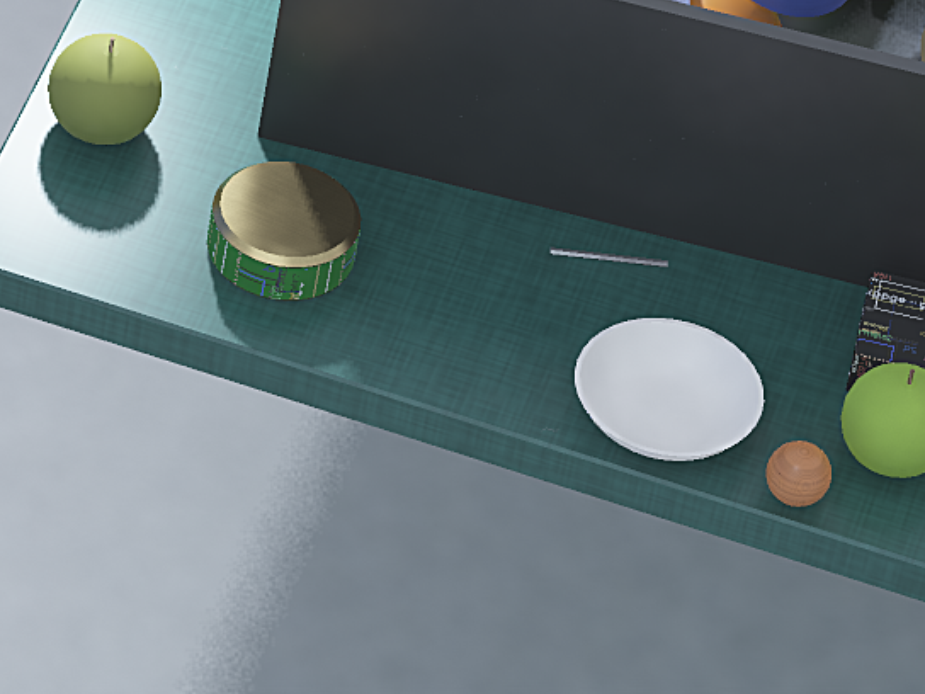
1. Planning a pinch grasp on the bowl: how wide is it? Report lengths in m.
0.1 metres
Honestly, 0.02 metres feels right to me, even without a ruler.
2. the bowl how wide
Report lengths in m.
0.1 metres
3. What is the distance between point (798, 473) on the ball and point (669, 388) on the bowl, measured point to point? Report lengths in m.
0.11 metres
